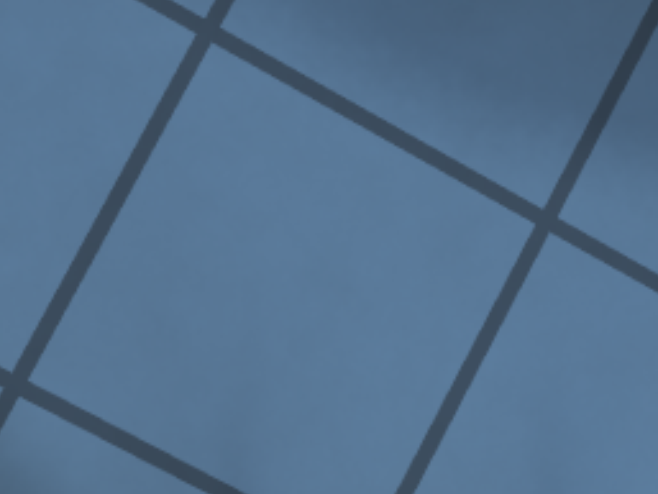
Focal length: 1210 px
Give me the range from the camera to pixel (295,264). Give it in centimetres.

10.4

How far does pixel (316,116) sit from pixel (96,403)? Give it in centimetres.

3.1

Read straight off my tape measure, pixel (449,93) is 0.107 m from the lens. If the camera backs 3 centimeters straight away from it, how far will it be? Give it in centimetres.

13.7

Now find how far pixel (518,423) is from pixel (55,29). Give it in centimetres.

5.3

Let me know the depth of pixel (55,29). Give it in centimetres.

10.1

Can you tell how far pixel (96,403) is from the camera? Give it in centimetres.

10.1

